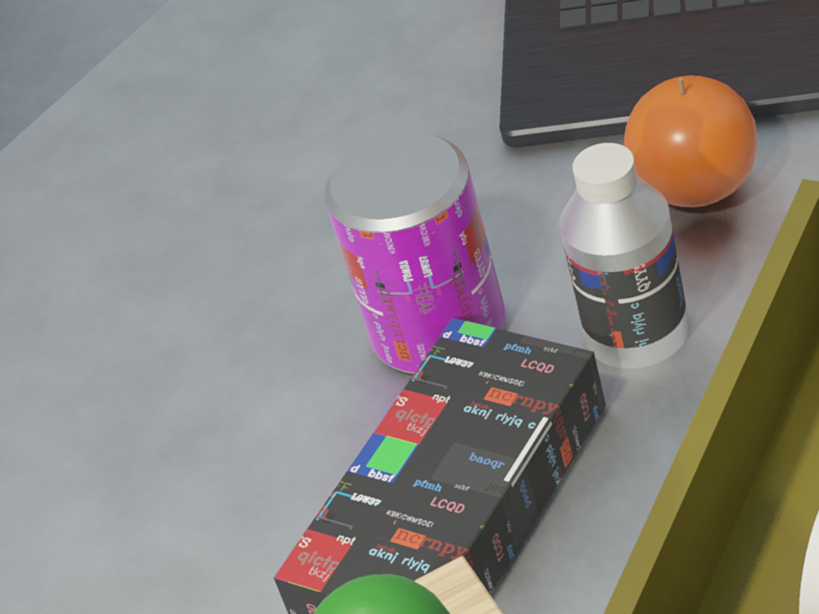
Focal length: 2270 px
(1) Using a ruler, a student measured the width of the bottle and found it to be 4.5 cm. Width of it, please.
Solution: 4.5 cm
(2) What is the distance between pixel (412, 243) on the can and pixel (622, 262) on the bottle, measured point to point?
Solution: 8.6 cm
